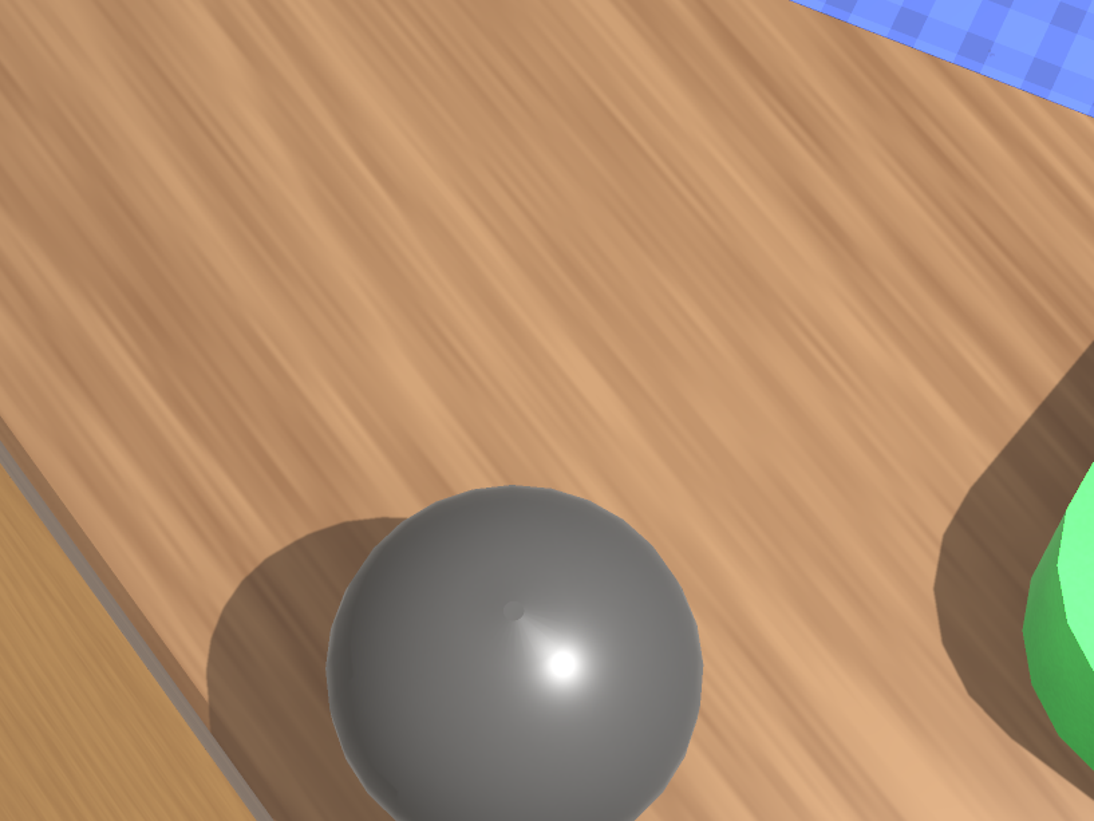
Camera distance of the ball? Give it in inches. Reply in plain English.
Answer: In camera coordinates, the ball has a depth of 13.1 in.
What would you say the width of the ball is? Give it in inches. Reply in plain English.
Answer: In reality, the ball is 1.9 in wide.
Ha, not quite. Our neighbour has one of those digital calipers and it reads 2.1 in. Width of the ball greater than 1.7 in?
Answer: yes
